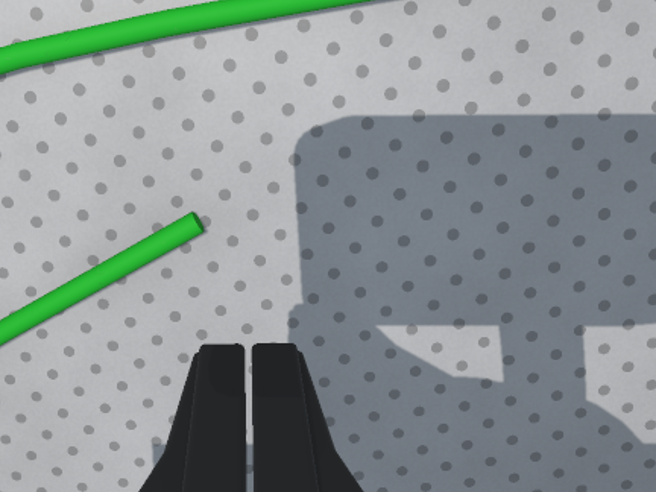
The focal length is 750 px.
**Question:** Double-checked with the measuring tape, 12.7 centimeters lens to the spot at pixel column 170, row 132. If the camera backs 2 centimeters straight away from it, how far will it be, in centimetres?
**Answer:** 14.7 centimeters

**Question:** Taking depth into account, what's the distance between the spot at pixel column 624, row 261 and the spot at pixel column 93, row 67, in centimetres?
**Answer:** 9.9 centimeters

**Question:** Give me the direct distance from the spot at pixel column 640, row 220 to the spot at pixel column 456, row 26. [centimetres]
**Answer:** 4.7 centimeters

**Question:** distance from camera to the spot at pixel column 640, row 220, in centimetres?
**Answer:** 13.8 centimeters

